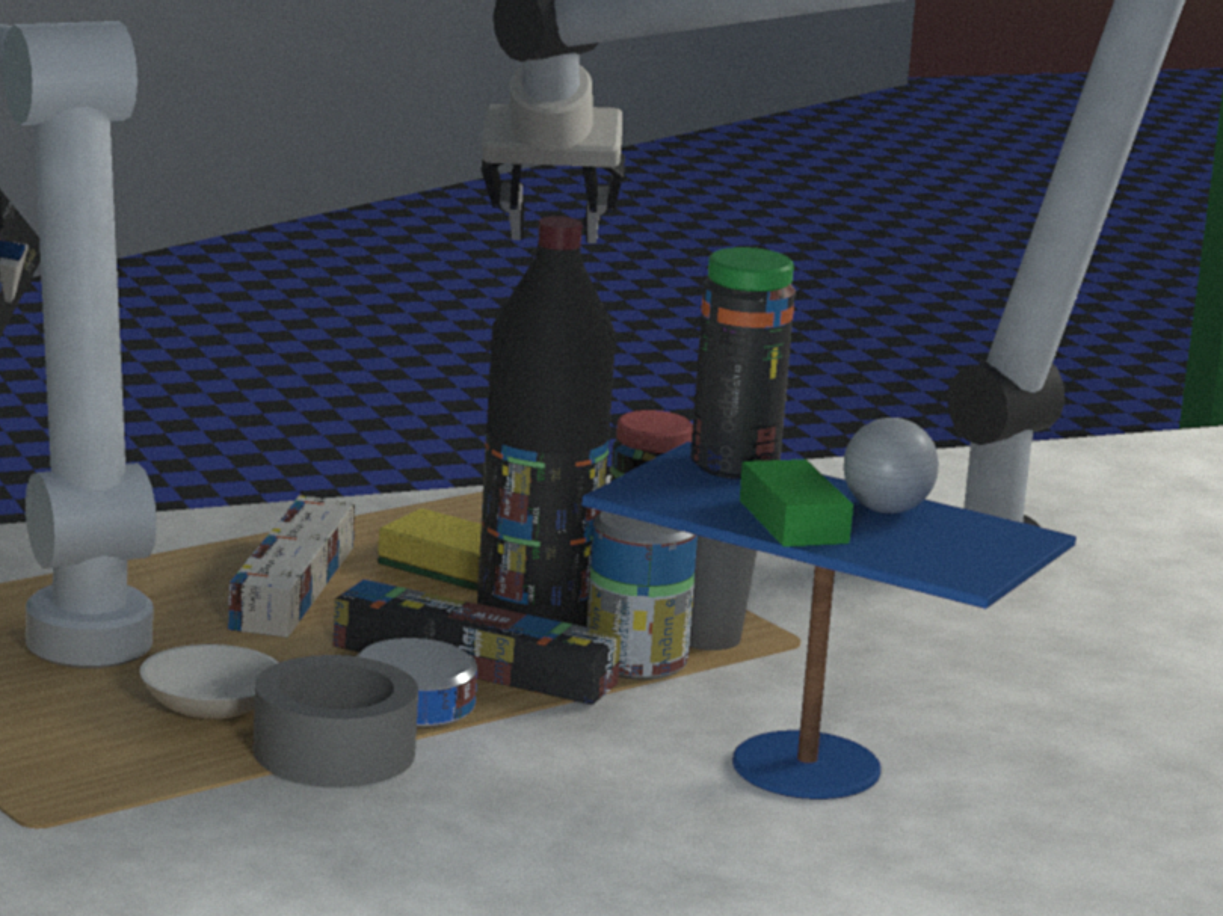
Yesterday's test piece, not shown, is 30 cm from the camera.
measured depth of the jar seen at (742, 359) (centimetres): 231
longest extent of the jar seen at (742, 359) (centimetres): 15
